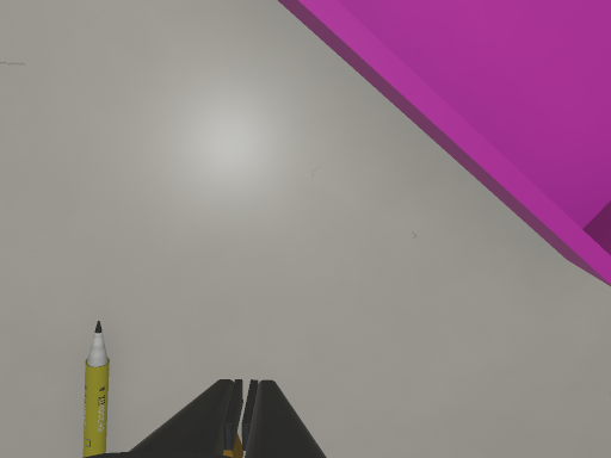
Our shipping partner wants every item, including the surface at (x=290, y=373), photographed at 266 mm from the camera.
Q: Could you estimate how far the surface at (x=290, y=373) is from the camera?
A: Around 228 mm.
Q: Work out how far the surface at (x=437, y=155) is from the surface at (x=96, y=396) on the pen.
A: Around 180 mm.
